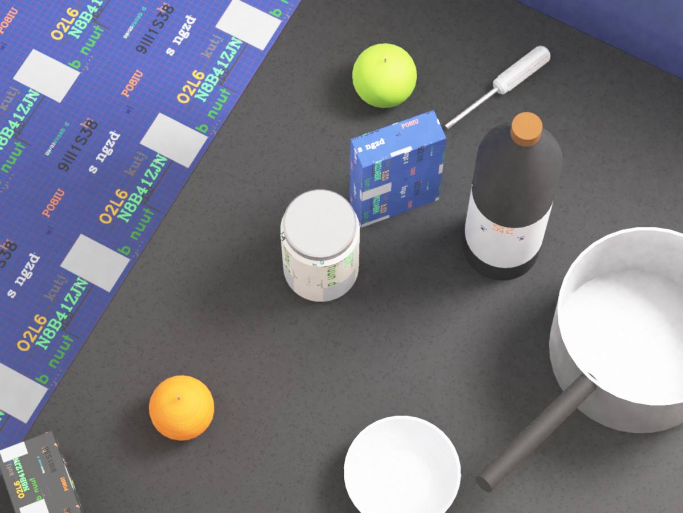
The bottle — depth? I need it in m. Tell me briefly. 1.85 m.
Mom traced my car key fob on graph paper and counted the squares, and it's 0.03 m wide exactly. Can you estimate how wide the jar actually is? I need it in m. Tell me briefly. It's about 0.08 m across.
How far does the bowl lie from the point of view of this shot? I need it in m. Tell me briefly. 1.98 m or so.
